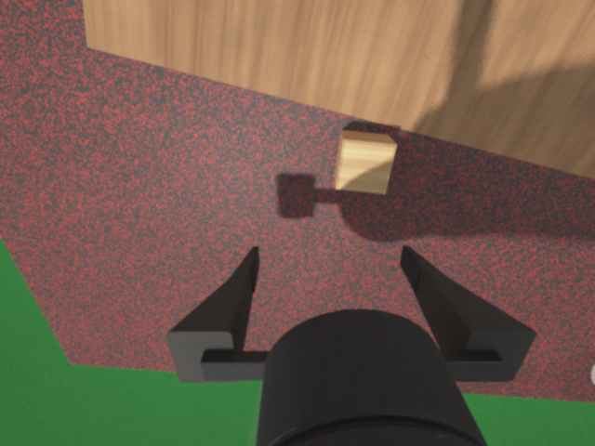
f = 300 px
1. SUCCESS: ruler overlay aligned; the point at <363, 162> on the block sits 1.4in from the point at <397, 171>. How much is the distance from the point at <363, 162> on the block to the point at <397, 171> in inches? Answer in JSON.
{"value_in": 1.4}
